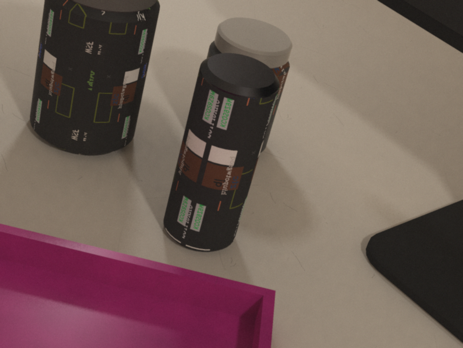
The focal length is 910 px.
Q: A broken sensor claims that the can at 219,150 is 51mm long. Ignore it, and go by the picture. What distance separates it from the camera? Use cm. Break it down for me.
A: Physical size ≈ 14.0 cm
Edge pixels: (196, 250), (245, 55)
Size in the image = √((245 − 196)² + (250 − 55)²) = 201 px
Depth = focal length × physical size / size in the image = 910 × 14.0 / 201 = 63.4 cm
